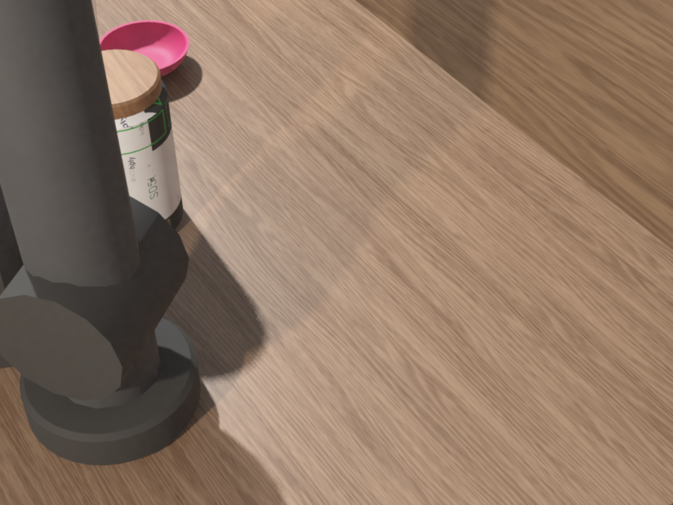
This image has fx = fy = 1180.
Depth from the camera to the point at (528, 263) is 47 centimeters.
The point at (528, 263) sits 47 centimeters from the camera.
